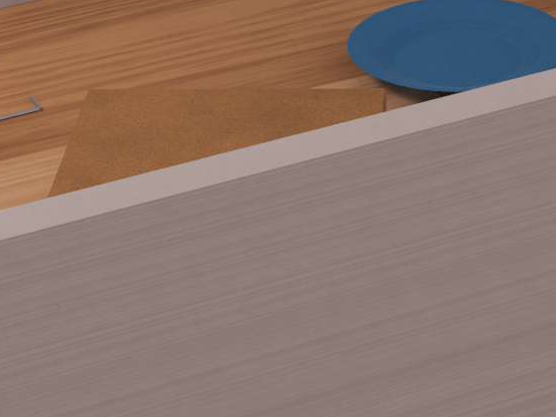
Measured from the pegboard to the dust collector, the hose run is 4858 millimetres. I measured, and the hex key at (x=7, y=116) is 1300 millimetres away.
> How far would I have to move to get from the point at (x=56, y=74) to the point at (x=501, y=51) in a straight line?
about 287 millimetres
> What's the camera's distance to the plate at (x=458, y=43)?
about 1355 millimetres
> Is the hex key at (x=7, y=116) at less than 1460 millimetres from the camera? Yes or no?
yes
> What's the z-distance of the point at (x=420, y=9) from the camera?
about 1382 millimetres
